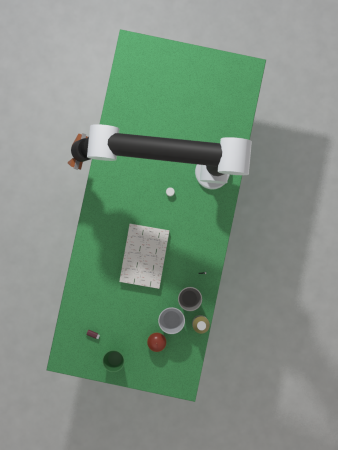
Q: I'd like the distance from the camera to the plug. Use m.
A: approximately 3.13 meters
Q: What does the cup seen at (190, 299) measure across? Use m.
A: approximately 0.08 meters
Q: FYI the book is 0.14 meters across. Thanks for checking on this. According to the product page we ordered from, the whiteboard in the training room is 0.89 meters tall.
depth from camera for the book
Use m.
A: approximately 3.09 meters
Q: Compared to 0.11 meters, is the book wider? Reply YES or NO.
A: YES
